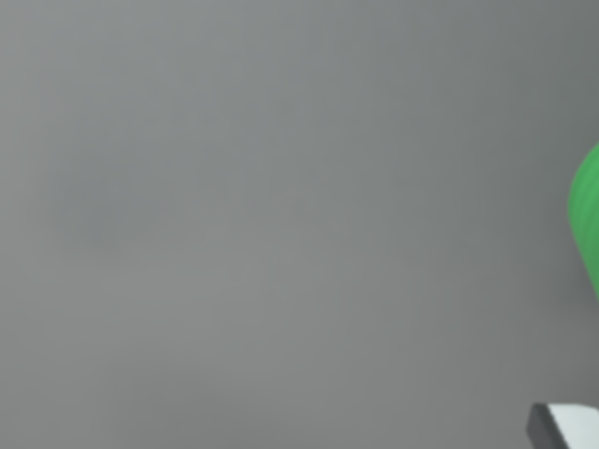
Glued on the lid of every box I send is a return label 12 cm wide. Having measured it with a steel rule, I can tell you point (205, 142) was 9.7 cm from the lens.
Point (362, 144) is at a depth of 9.5 cm.
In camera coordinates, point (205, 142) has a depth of 9.7 cm.
